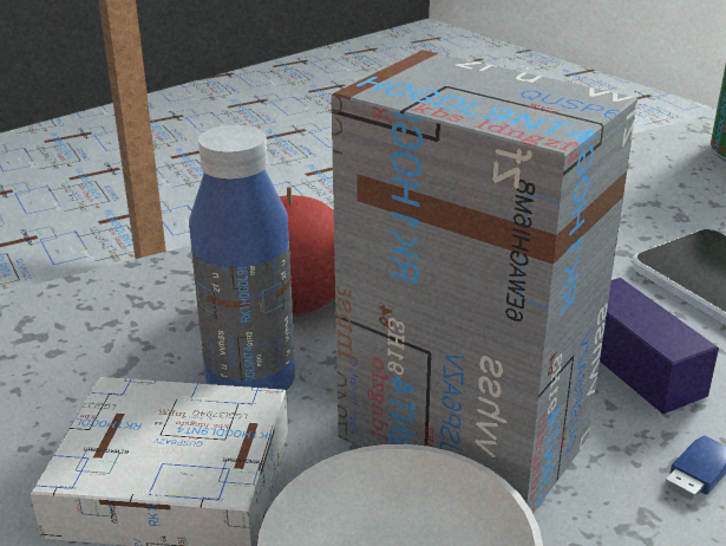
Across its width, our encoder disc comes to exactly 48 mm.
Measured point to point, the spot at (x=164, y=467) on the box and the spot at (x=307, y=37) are 3443 mm apart.
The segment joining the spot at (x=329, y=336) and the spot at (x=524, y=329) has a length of 186 mm.
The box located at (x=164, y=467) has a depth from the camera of 406 mm.
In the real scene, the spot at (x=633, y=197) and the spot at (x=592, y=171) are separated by 343 mm, point to point.
